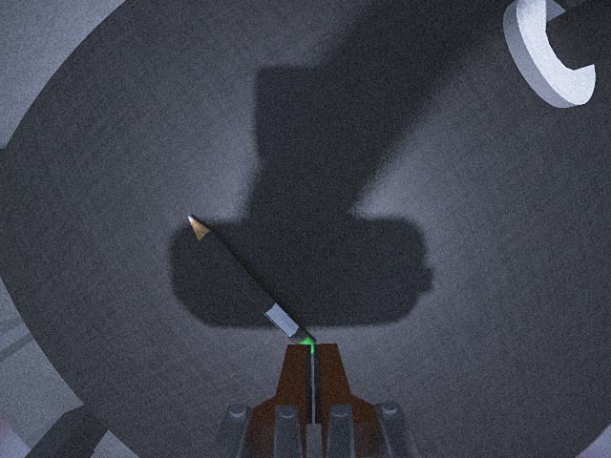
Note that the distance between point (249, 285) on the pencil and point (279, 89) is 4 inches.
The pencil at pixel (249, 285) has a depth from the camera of 5 inches.
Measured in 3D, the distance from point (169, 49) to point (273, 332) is 7 inches.
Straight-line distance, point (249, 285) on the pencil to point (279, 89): 4 inches.
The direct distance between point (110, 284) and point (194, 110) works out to 5 inches.
